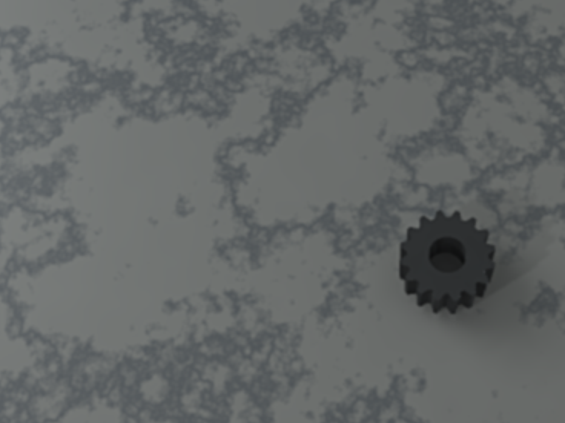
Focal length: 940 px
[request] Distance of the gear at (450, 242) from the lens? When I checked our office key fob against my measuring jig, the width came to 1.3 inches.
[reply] 12.7 inches
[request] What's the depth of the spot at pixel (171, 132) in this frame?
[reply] 14.3 inches
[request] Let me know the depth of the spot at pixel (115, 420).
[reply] 12.8 inches
